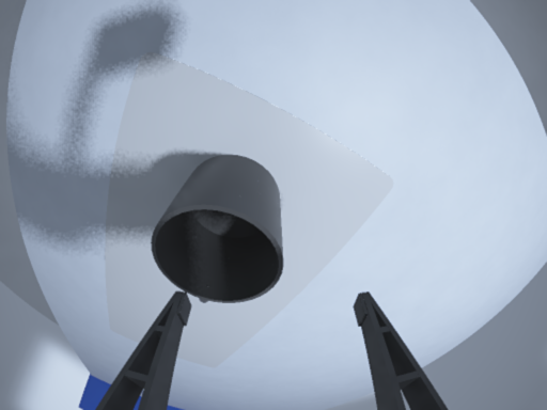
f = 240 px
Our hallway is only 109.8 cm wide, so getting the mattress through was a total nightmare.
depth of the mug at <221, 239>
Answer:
22.5 cm.
